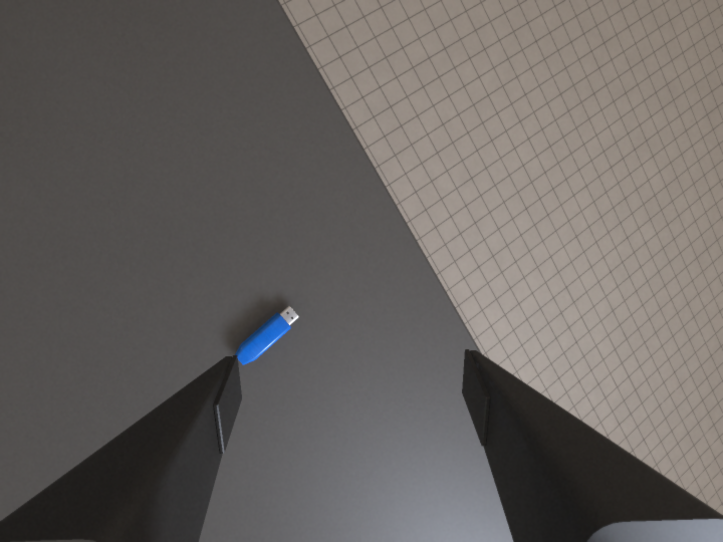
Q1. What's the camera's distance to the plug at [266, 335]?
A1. 0.265 metres.

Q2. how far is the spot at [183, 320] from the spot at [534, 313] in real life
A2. 1.223 metres.

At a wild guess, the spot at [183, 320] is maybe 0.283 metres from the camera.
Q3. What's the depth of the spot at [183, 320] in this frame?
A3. 0.259 metres.

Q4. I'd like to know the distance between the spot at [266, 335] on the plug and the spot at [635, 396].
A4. 1.518 metres.

